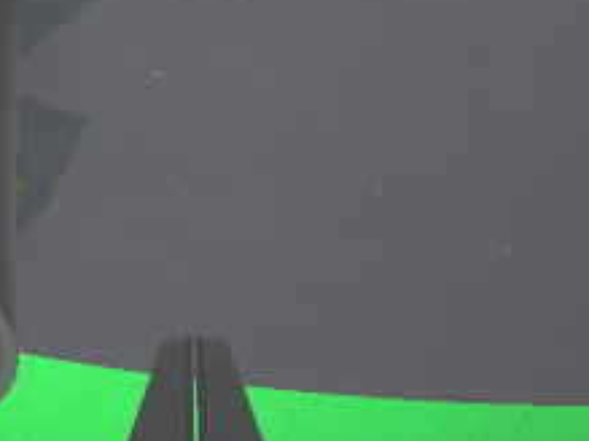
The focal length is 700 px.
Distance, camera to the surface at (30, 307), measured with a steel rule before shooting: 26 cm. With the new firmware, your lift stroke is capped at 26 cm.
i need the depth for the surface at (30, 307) 26 cm
